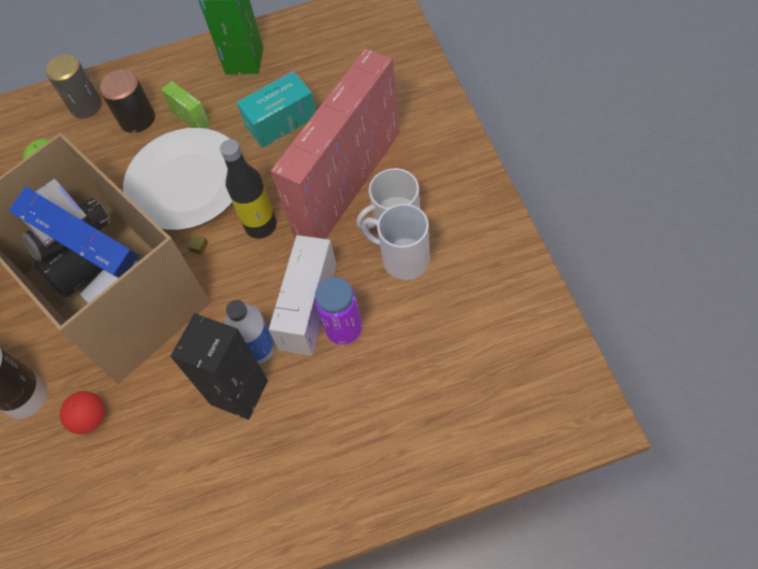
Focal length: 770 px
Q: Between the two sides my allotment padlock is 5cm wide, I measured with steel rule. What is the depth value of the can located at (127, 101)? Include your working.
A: Real span ≈ 7.0 cm
Opposite edges: (111, 110), (143, 92)
Span in the image = √((143 - 111)² + (110 - 92)²) = 37 px
Distance = focal length · real span / span in the image = 770 · 7.0 / 37 = 145.7 cm
